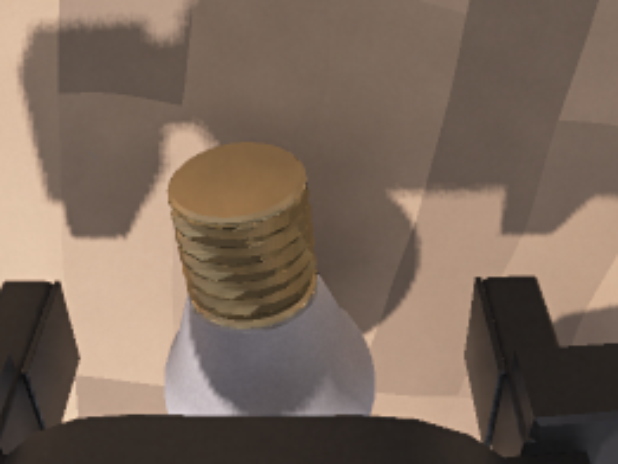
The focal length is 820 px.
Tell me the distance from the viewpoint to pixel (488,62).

156 millimetres.

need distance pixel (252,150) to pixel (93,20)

40 millimetres.

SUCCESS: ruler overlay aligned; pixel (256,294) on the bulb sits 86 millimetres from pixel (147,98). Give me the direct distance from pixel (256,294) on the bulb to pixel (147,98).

86 millimetres.

